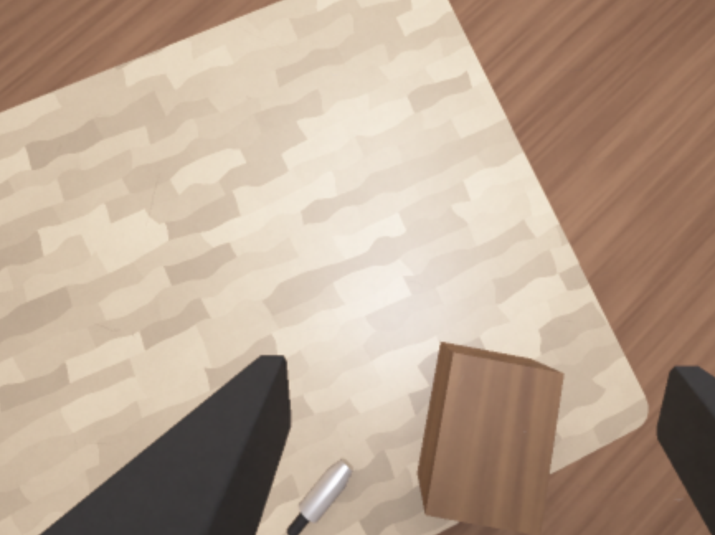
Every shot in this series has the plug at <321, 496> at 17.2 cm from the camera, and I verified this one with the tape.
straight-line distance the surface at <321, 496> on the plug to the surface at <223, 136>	12.6 cm
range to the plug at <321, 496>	17.2 cm
